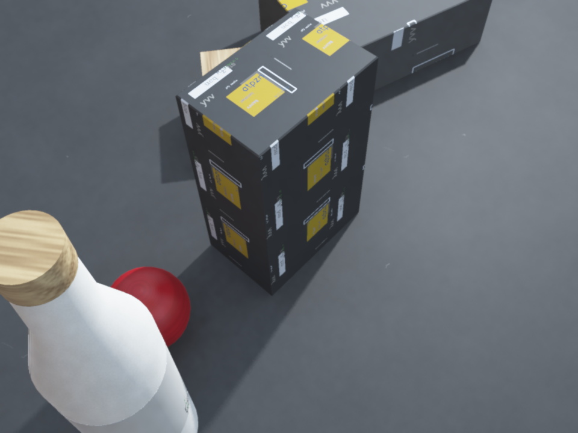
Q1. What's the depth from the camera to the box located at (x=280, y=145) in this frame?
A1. 34.4 centimeters

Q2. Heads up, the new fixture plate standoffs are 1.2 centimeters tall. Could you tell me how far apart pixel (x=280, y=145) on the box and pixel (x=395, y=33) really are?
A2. 23.5 centimeters

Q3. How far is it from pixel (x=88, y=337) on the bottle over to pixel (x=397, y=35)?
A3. 37.4 centimeters

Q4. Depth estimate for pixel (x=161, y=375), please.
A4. 31.6 centimeters

